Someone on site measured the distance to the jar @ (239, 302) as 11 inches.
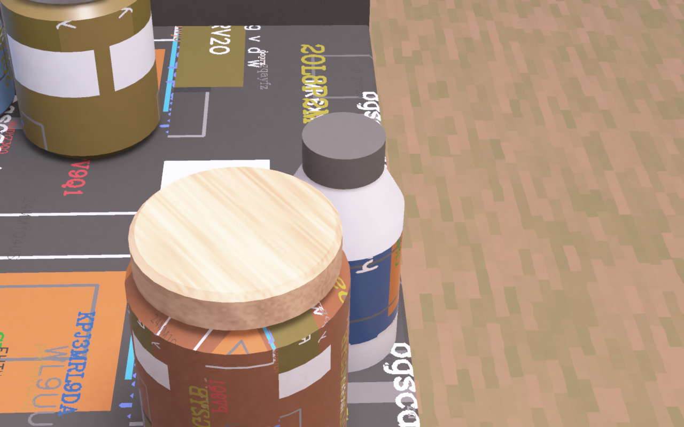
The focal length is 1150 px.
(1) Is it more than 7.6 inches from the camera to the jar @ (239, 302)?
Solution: yes
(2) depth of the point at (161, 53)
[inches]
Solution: It's 21.7 inches away.
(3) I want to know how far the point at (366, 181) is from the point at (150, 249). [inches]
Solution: I get 3.2 inches.
